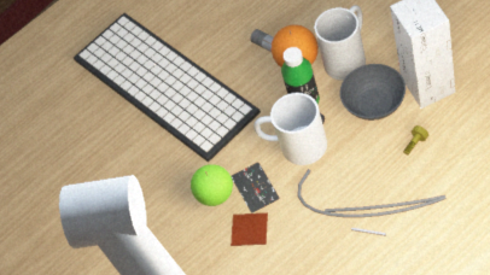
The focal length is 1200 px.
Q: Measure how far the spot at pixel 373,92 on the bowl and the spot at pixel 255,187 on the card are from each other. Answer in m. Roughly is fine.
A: 0.3
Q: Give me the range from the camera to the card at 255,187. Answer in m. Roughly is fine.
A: 2
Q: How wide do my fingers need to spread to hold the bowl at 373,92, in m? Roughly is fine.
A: 0.1
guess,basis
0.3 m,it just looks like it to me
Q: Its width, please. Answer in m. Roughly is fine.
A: 0.1
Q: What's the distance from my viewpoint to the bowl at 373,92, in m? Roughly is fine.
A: 2.1
